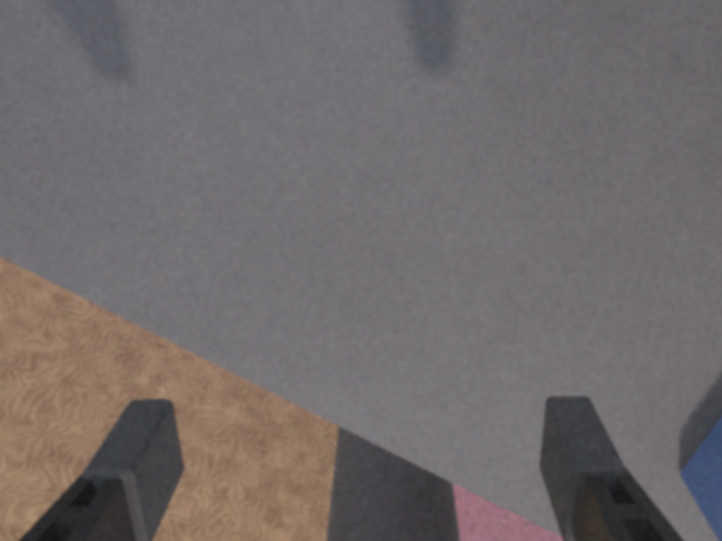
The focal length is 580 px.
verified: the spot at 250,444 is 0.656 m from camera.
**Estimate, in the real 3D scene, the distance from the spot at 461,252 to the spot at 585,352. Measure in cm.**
5.5

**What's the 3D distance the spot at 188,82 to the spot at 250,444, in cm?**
56.5

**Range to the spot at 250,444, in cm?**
65.6

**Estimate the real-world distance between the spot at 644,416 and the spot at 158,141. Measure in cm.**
17.7

